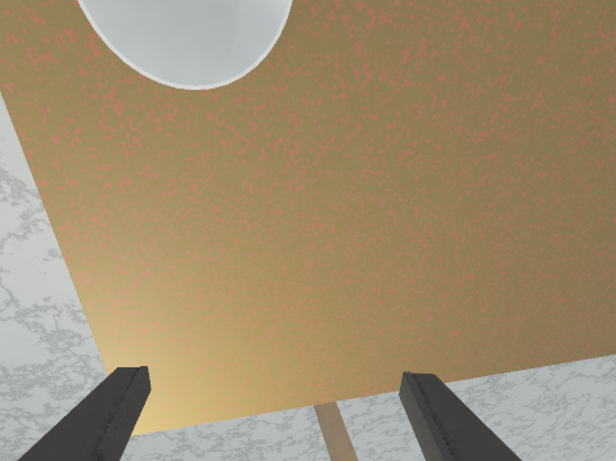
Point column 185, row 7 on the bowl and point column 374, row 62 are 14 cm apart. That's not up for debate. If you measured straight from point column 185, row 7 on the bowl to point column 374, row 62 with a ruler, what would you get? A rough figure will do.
14 cm.
